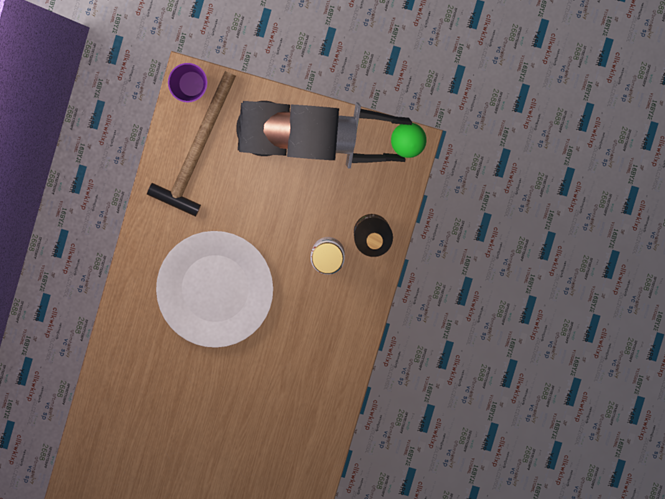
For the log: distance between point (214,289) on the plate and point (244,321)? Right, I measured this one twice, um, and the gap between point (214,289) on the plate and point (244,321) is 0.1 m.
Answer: 0.1 m.
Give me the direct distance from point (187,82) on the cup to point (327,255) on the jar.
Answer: 0.52 m.
